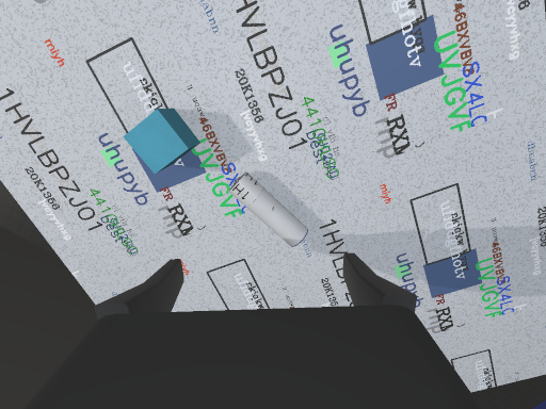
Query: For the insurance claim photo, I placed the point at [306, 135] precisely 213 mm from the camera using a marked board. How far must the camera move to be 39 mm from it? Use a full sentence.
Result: That would be 174 mm.
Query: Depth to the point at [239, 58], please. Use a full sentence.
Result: Along the camera's viewing axis, the point at [239, 58] is 195 mm out.
